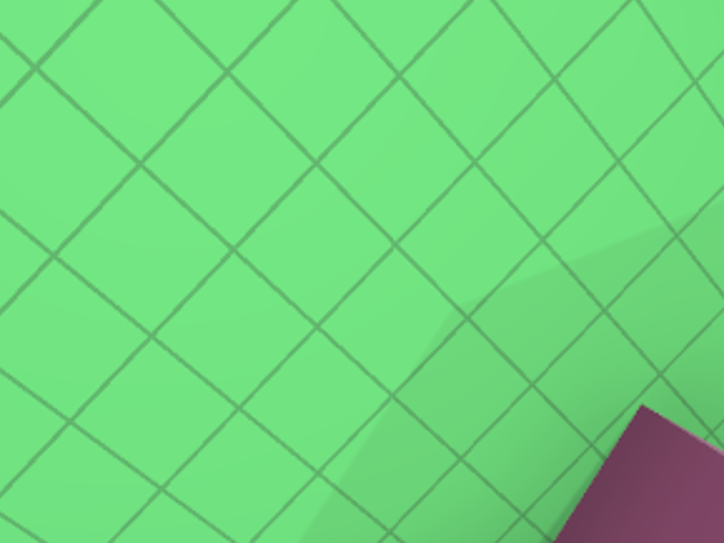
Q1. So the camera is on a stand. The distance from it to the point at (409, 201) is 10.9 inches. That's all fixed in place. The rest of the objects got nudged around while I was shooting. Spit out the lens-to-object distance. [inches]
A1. 10.9 inches.

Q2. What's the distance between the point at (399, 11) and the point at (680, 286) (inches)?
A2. 5.3 inches

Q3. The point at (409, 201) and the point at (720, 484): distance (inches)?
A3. 5.1 inches

